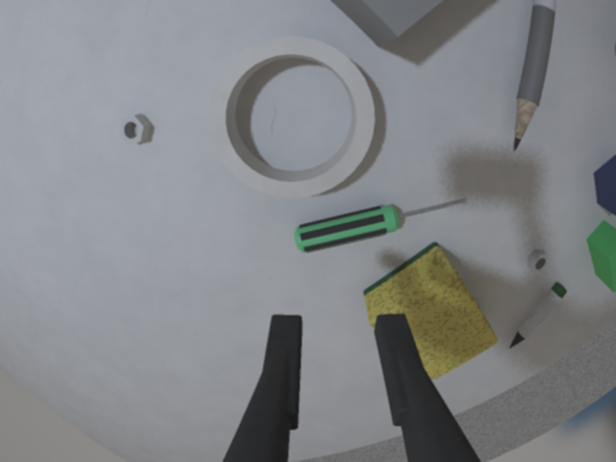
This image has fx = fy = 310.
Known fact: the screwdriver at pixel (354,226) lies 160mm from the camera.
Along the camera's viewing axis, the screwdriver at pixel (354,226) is 160mm out.
